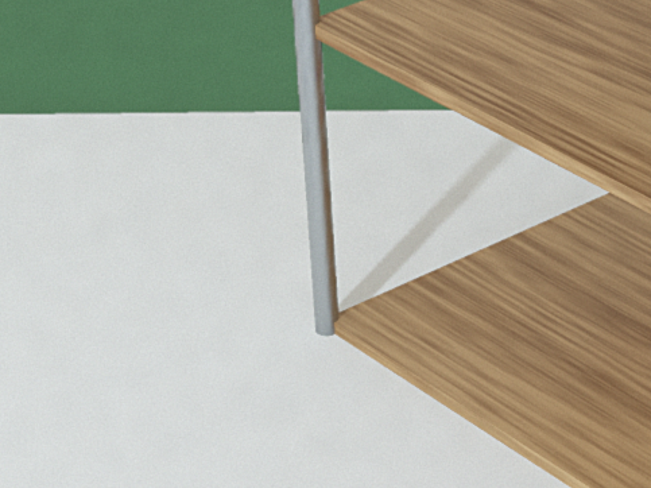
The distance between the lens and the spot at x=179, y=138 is 1426 mm.
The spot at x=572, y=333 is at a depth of 1209 mm.
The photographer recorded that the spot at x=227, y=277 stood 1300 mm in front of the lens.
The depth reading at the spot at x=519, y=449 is 1143 mm.
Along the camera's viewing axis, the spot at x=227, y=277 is 1300 mm out.
